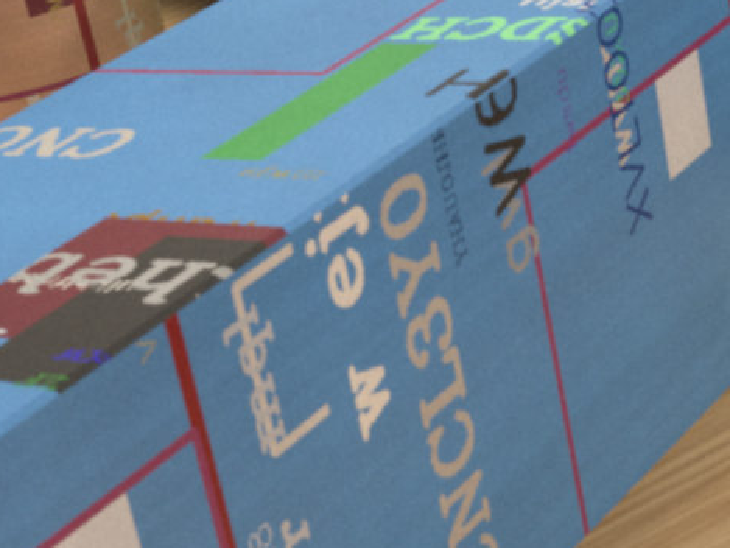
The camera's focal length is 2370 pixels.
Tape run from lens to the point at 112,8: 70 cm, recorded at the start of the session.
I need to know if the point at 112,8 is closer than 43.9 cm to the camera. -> no
